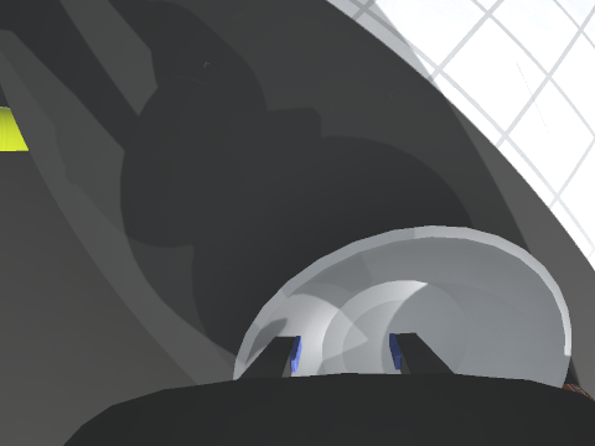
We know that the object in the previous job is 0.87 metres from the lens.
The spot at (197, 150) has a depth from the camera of 0.127 metres.
